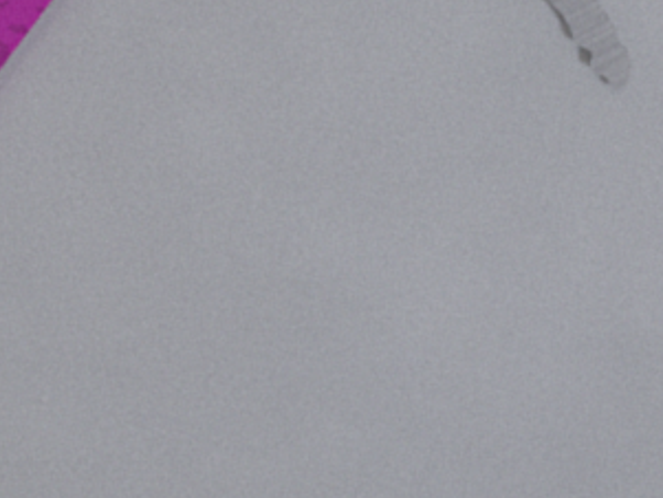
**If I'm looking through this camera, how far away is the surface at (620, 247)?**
9 inches

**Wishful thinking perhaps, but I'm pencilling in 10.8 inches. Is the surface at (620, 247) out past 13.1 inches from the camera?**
no

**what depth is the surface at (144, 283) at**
9.3 inches

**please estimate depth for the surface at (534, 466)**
10 inches

